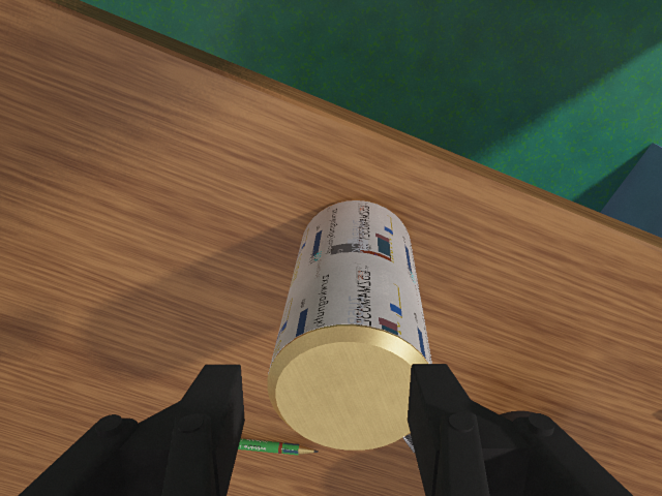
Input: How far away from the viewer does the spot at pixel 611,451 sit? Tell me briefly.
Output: The camera is separated from the spot at pixel 611,451 by 359 mm.
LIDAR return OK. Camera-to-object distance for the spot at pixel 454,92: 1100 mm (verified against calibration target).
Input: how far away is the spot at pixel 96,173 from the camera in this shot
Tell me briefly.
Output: The spot at pixel 96,173 sits 287 mm from the camera.
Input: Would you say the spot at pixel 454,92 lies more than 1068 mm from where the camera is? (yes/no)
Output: Yes.
